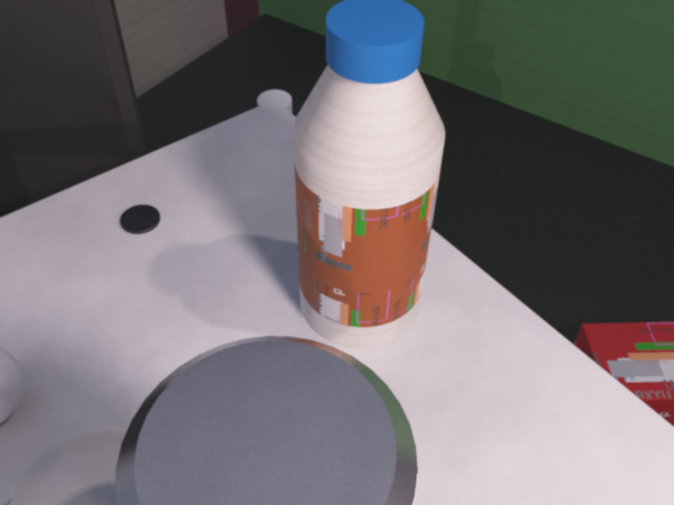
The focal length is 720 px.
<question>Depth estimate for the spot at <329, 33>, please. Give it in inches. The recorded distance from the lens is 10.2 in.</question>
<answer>10.2 in</answer>
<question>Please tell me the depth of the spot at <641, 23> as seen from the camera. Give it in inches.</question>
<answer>about 37.9 in</answer>
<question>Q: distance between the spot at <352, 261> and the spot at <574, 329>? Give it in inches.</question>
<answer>about 24.3 in</answer>
